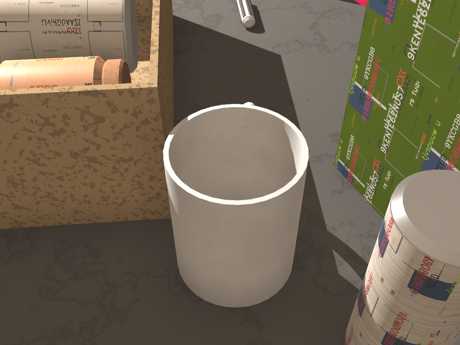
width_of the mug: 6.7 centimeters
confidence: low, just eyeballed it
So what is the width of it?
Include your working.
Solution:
Depth ≈ 29.0 cm
Endpoints: (171, 214), (302, 196)
Apparent span = √((302 - 171)² + (214 - 196)²) = 132 px
Focal length ≈ 510 px
Real span = depth × apparent span / focal length = 29.0 × 132 / 510 = 7.5 cm
